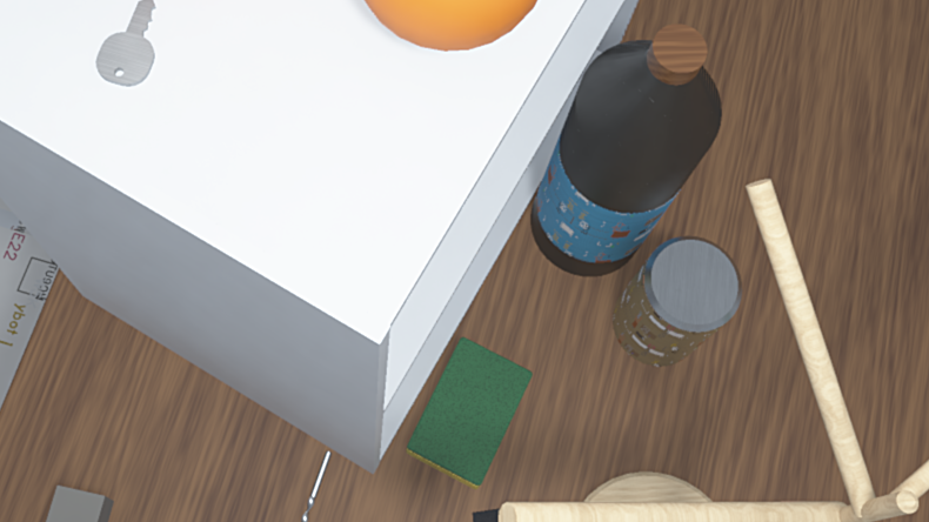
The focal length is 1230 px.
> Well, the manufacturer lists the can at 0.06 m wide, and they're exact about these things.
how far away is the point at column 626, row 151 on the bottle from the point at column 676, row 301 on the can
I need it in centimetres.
14
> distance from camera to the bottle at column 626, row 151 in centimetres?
70.5
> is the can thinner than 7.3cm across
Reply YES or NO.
YES
